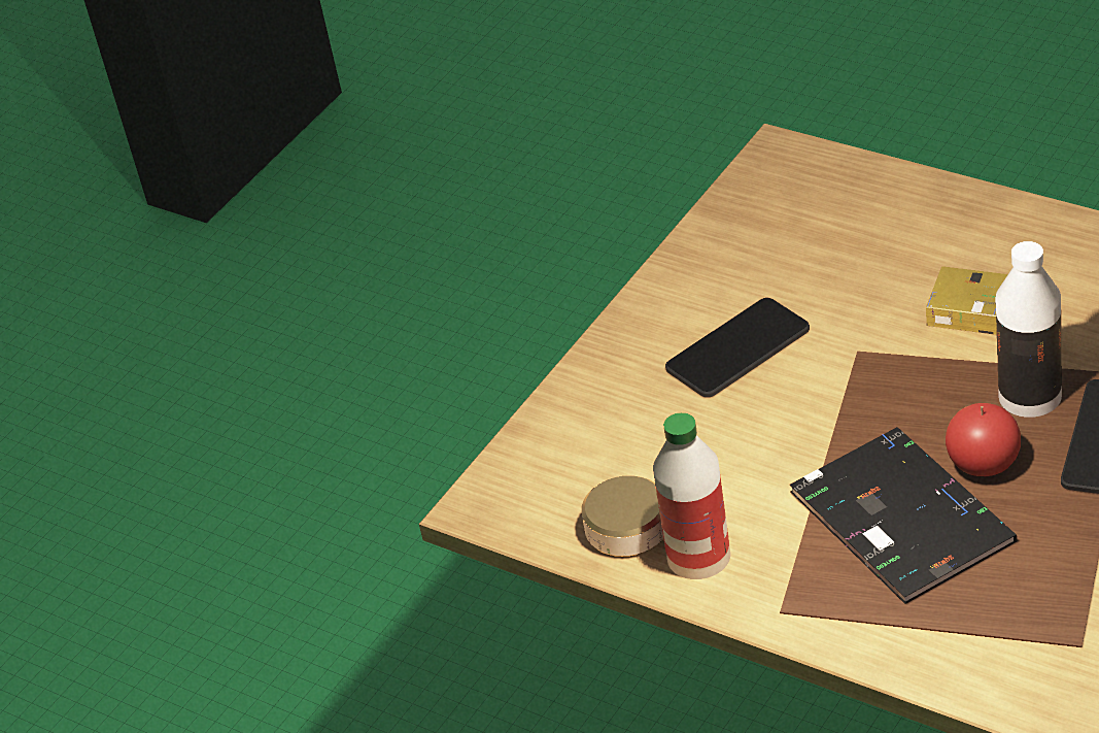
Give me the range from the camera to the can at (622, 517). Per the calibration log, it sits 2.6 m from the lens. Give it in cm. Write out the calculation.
Distance from the camera ≈ 260.0 cm (as stated)
So the depth is 260.0 cm.
